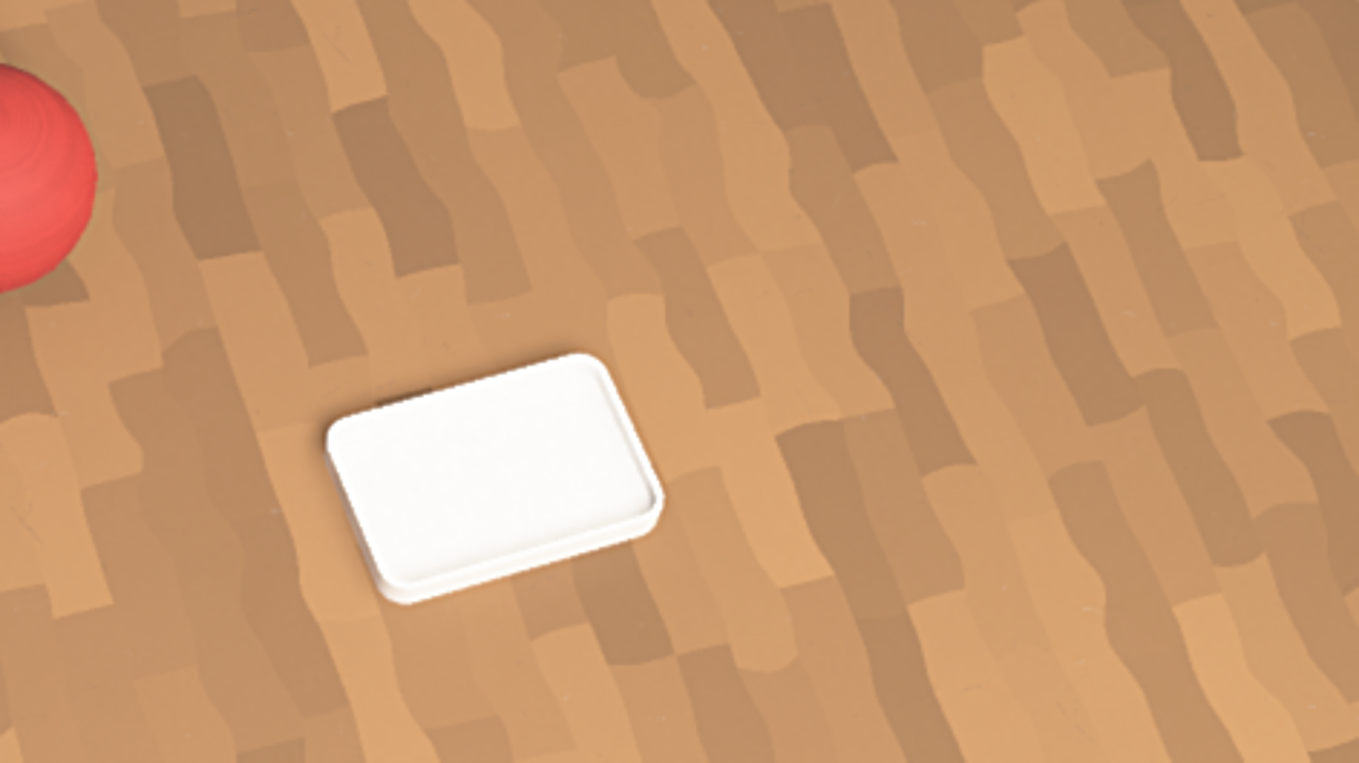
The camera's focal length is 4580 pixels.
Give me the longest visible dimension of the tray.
0.11 meters
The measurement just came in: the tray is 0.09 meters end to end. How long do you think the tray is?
0.09 meters
